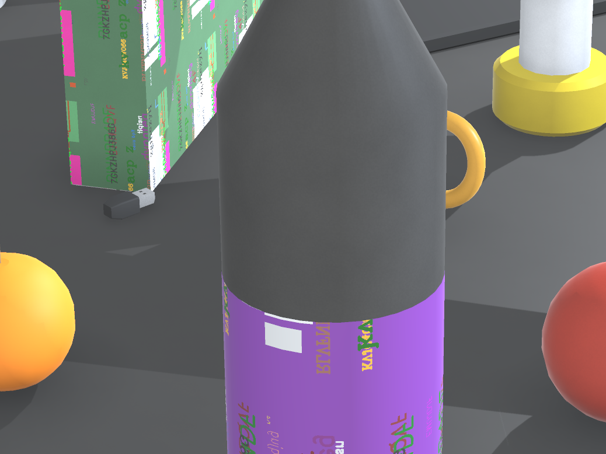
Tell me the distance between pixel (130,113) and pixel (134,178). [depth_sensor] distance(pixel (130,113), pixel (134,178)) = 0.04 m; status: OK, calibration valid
0.04 m
